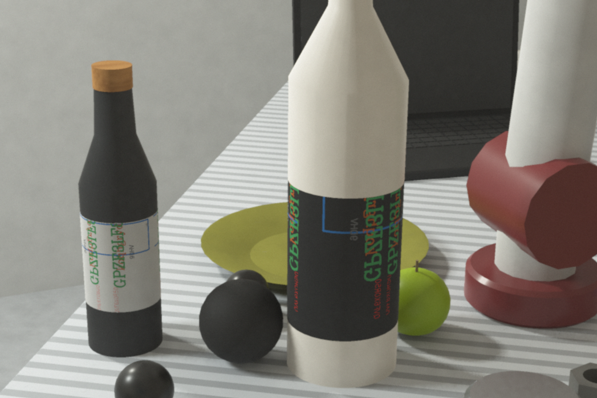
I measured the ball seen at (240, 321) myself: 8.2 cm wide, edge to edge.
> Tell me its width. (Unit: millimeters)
82
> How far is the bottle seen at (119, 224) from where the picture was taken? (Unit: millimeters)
1110
